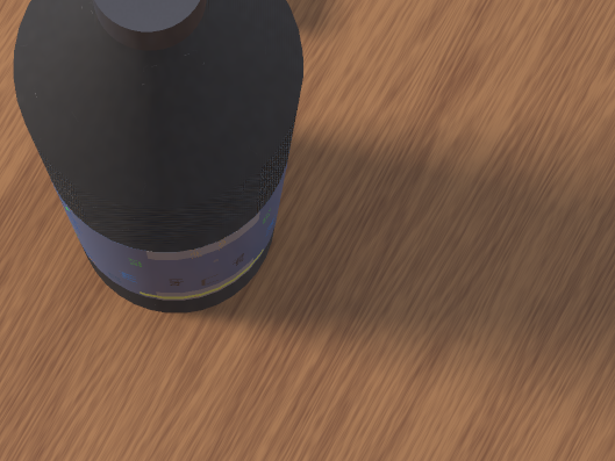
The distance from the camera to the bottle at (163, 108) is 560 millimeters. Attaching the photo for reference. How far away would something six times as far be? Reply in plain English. It works out to 3360 millimeters.
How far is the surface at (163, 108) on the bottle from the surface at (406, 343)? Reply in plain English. It comes to 367 millimeters.
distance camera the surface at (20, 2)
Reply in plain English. It's 919 millimeters away.
